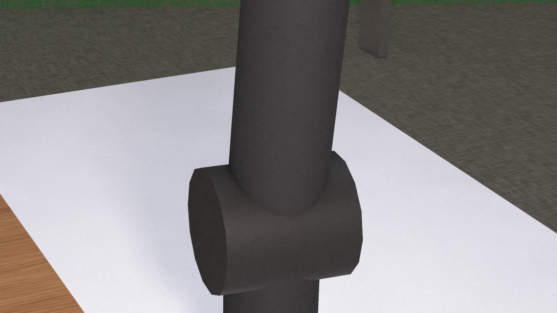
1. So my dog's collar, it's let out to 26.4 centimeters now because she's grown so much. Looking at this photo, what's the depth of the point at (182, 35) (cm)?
415.9 centimeters.
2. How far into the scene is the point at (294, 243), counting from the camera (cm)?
63.1 centimeters.
